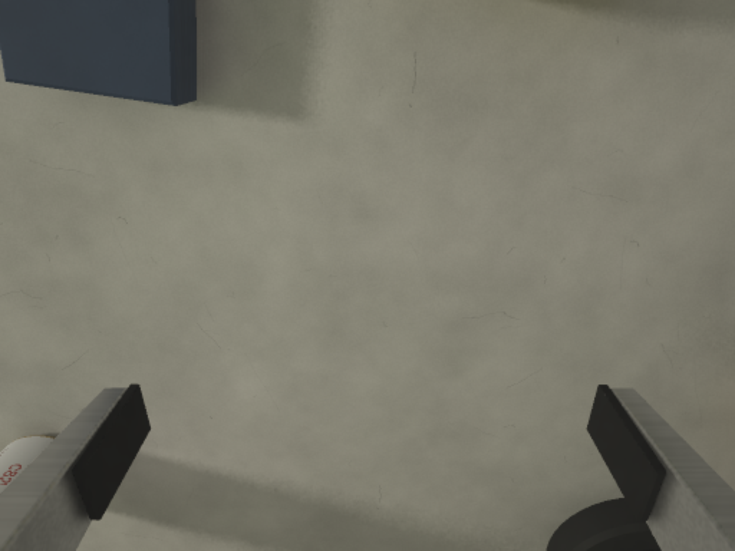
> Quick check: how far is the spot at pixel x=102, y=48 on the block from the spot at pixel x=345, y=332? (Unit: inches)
5.9
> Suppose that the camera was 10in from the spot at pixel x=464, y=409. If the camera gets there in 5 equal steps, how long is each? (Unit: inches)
2
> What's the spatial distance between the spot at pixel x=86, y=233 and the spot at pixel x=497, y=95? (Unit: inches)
7.2
